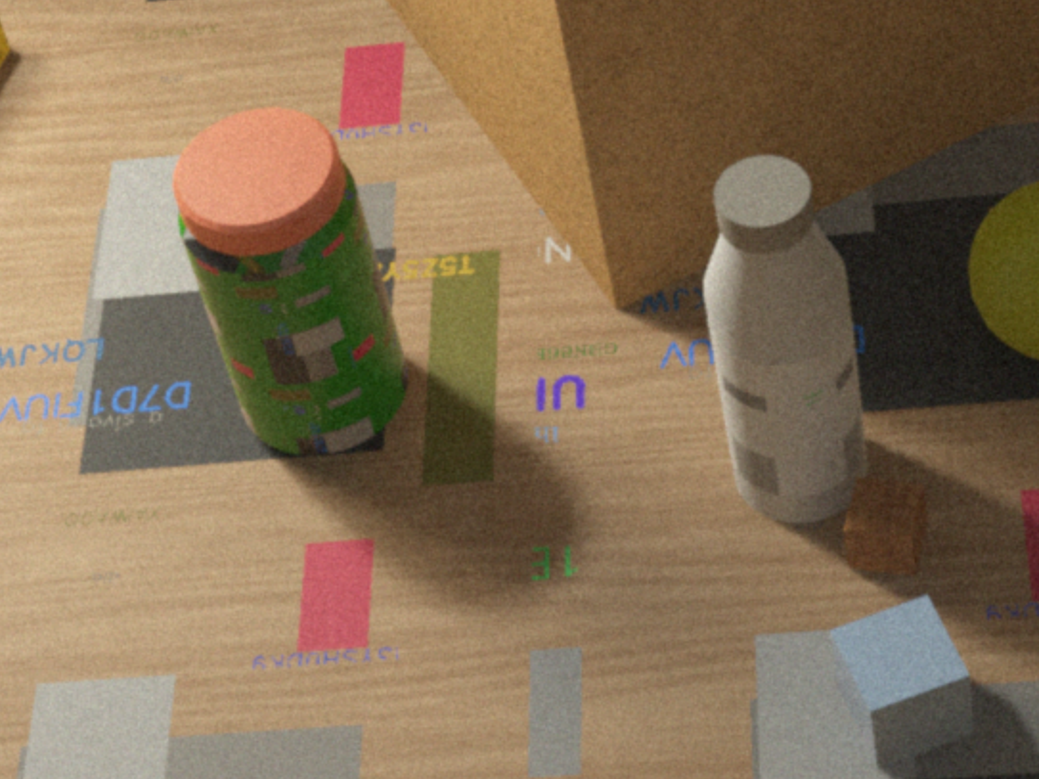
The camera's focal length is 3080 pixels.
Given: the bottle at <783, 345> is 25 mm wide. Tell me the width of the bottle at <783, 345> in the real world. 25 mm
